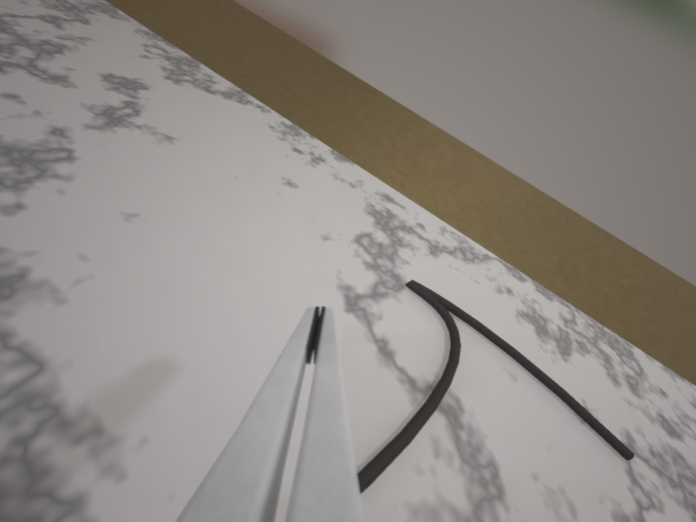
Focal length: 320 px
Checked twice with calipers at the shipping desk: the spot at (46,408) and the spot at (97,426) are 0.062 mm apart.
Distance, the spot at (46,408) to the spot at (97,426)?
That 0.062 mm doesn't fit this picture. I'd estimate 19 mm.
